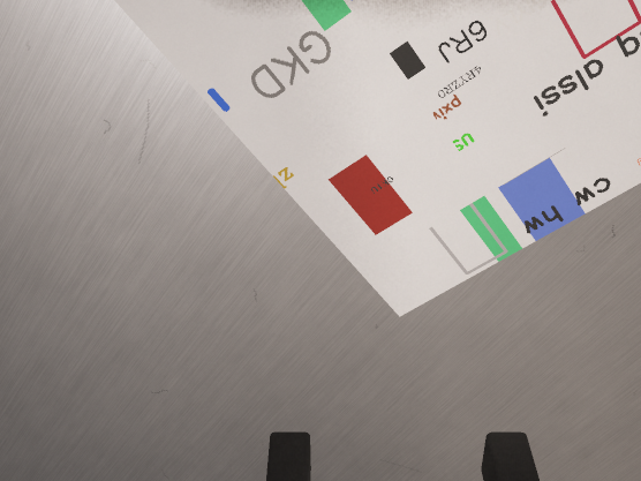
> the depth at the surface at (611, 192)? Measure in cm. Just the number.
37.6
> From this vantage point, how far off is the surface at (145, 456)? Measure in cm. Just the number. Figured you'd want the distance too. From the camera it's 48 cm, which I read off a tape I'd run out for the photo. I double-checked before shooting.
48
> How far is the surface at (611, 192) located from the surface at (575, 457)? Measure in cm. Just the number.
20.3
